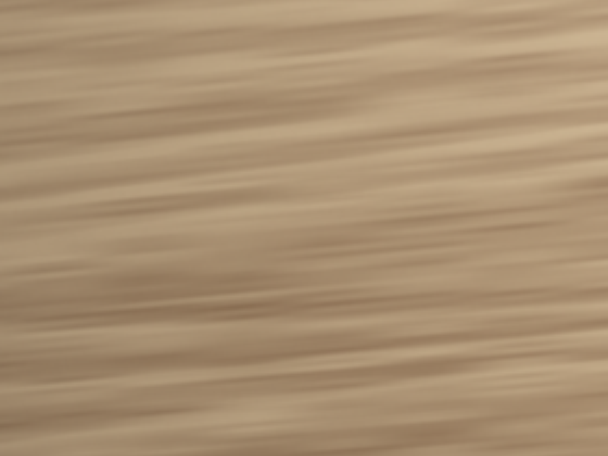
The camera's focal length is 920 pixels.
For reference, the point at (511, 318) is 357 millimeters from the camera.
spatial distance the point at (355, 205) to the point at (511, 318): 76 millimeters.
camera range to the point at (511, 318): 357 millimeters.
